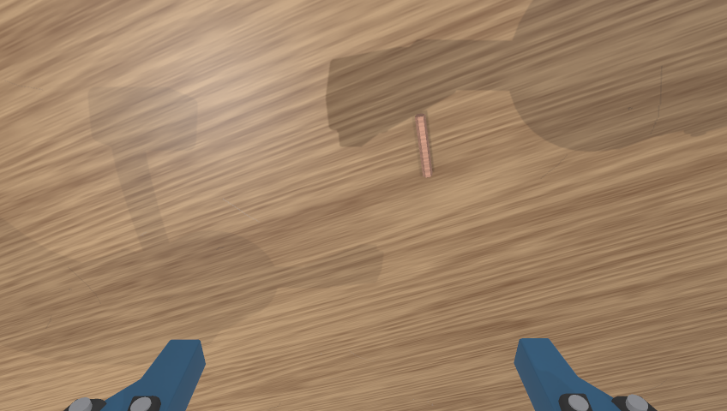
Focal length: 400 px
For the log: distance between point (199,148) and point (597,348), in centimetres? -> approx 30 cm
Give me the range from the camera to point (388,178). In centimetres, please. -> 21 cm from the camera.
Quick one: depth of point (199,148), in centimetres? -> It's 20 cm away.
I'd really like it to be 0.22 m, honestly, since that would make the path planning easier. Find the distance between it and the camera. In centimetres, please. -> Close to 20 cm.
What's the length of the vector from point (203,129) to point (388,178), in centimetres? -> Roughly 9.6 cm.
